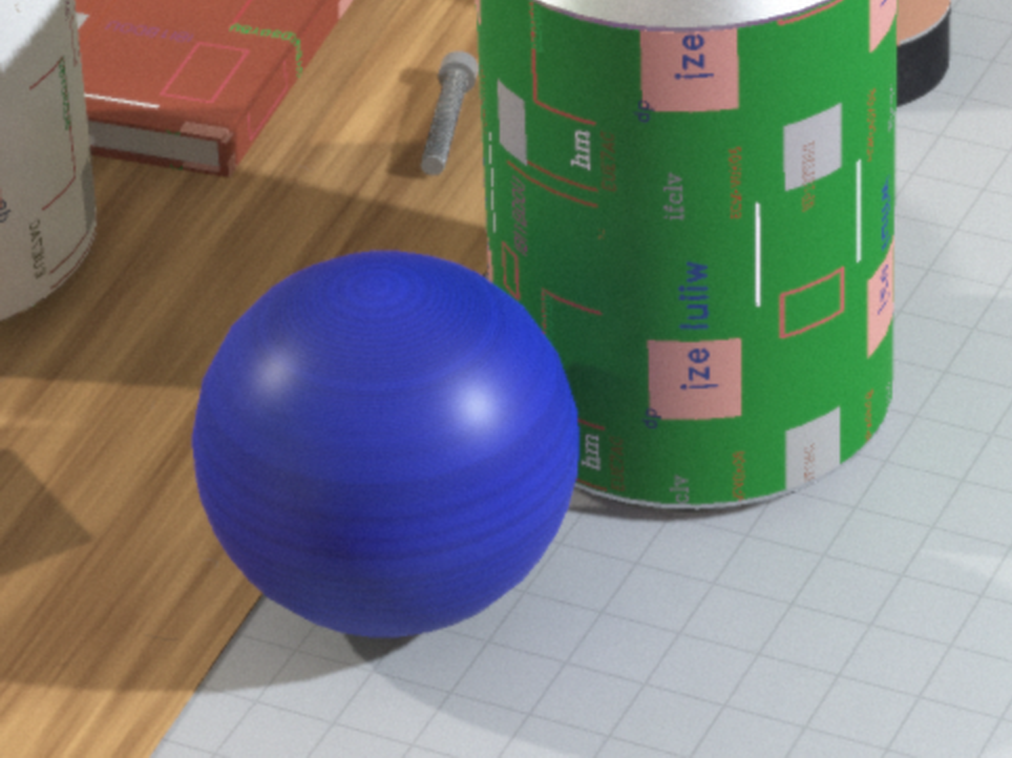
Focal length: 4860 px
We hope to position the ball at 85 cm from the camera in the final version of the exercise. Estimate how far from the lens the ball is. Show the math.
Physical size ~ 6.5 cm
Opposite edges: (232, 558), (538, 328)
Apparent size = sqrt((538 - 232)**2 + (558 - 328)**2) = 383 px
Depth = focal length * physical size / apparent size = 4860 * 6.5 / 383 = 82.5 cm
